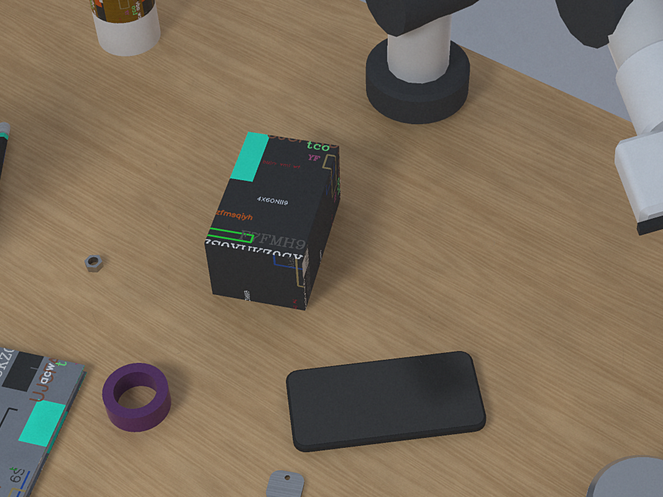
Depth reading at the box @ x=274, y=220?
93.9 cm
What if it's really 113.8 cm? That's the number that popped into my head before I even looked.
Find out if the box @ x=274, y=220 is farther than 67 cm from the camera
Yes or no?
Yes
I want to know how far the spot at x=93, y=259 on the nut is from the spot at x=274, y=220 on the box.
16.4 cm
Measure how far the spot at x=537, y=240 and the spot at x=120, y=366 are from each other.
35 cm
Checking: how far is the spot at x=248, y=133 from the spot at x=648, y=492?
42 cm
